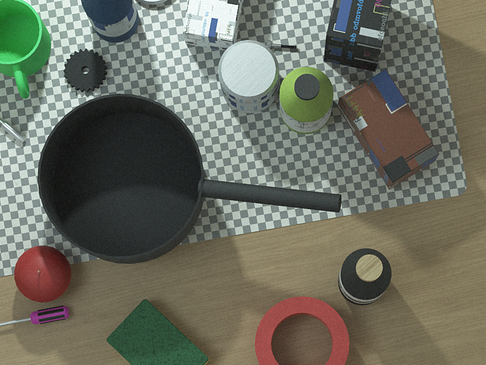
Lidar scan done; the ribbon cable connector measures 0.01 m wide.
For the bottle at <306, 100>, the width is 0.06 m.
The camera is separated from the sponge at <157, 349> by 2.46 m.
